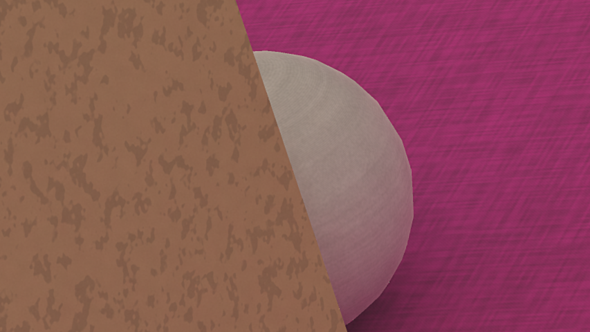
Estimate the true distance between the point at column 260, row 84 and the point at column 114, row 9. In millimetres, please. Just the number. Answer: 45
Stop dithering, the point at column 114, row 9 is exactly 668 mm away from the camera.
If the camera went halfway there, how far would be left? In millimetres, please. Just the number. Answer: 334
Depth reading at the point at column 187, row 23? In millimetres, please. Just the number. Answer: 688
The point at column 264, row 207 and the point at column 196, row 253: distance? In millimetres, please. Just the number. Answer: 25
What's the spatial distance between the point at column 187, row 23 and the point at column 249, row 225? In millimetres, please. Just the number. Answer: 43
